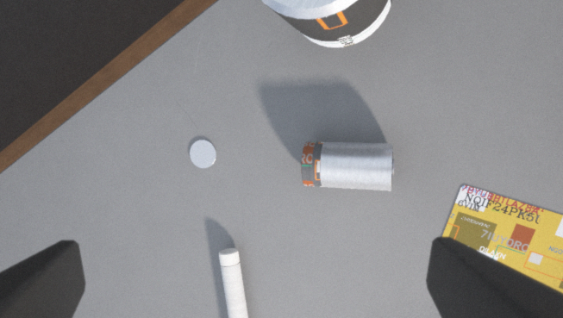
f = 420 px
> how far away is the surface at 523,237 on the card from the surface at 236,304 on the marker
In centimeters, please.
approximately 21.6 centimetres
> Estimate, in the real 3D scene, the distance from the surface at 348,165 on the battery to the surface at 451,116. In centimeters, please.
approximately 8 centimetres
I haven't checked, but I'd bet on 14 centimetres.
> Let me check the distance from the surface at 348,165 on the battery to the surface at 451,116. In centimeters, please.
approximately 8 centimetres
